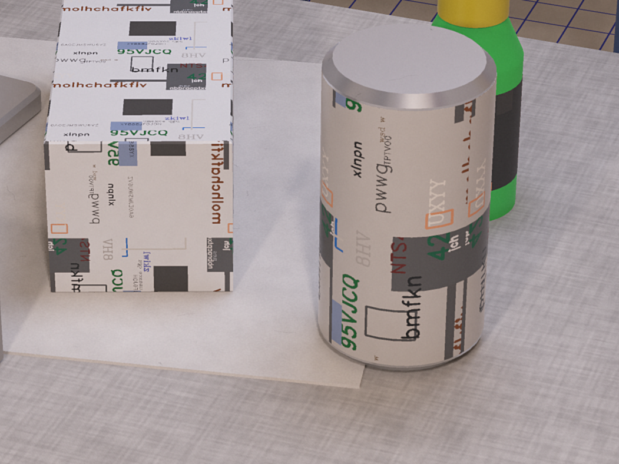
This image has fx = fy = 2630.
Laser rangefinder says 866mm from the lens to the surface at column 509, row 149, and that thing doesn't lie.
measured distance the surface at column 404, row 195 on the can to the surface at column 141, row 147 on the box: 92mm
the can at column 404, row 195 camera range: 761mm
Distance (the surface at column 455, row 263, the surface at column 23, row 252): 155mm
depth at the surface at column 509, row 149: 866mm
